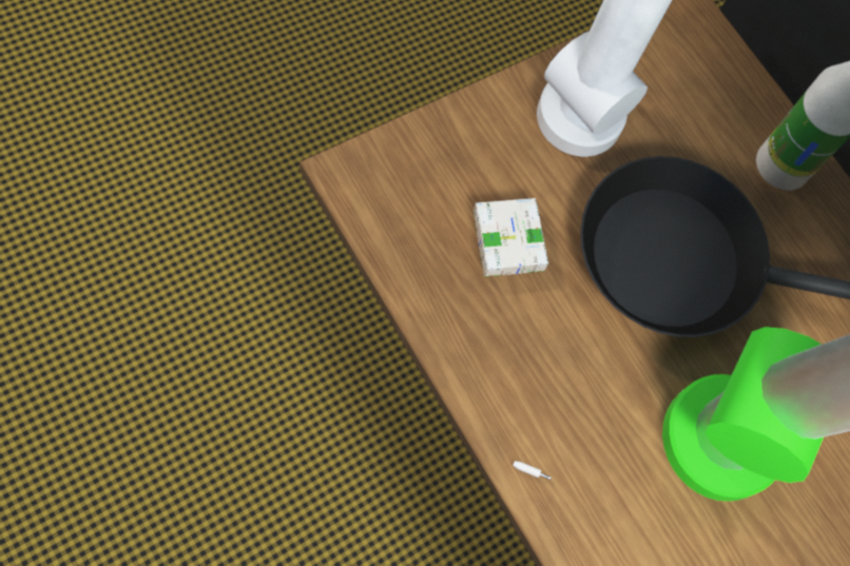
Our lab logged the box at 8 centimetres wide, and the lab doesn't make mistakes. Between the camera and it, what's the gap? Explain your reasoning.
Actual size = 8.0 cm (from the question)
Edges: (478, 242), (541, 231)
Size in the image = sqrt((541 - 478)^2 + (242 - 231)^2) = 64 px
Focal length: about 1040 px
Depth = focal length * actual size / size in the image = 1040 * 8.0 / 64 = 130.0 cm
